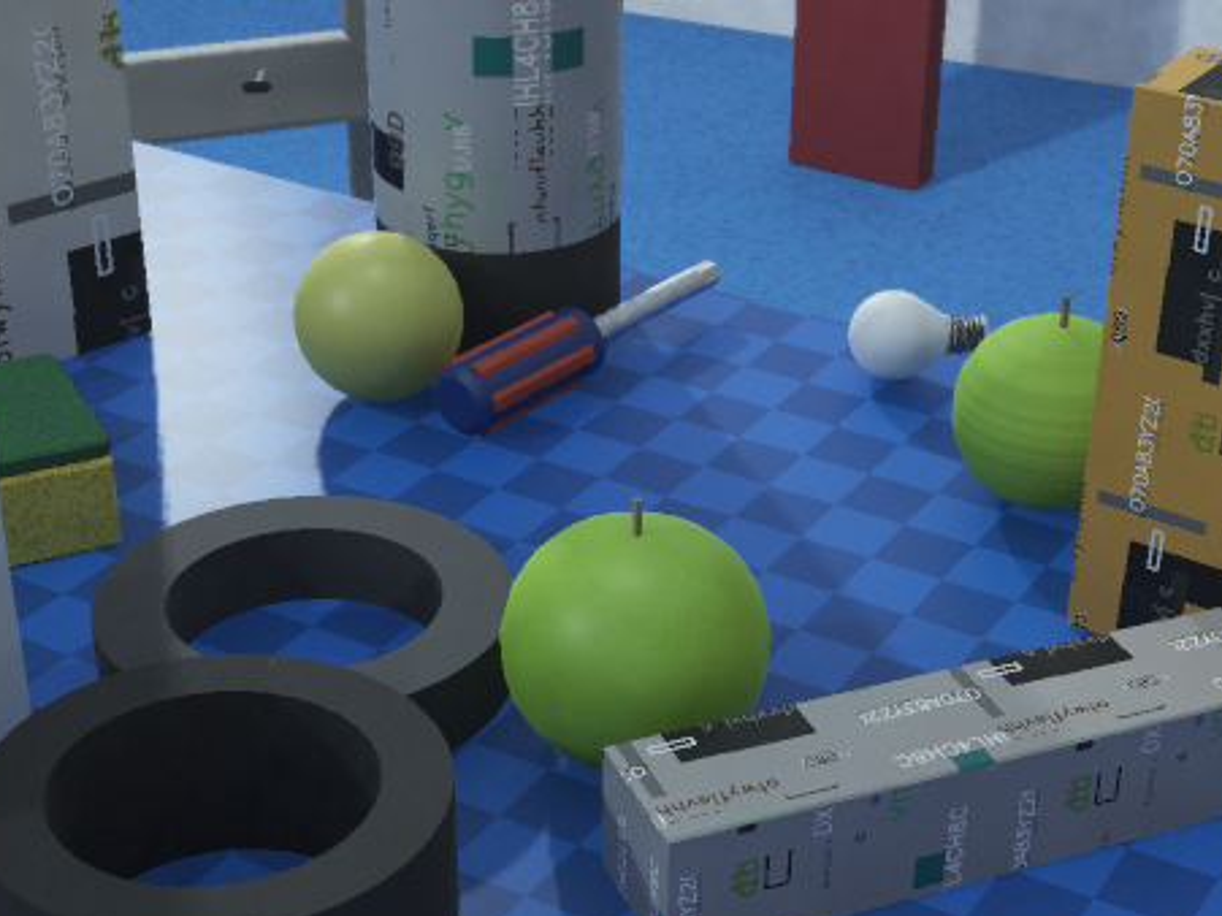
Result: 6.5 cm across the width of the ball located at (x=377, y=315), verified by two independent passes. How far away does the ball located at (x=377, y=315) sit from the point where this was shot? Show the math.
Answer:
Physical span ≈ 6.5 cm (as stated)
Edge pixels: (293, 315), (461, 315)
Span in the image = 461 - 293 = 168 px
Focal length ≈ 2390 px
Depth = focal length * physical span / span in the image = 2390 * 6.5 / 168 = 92.5 cm
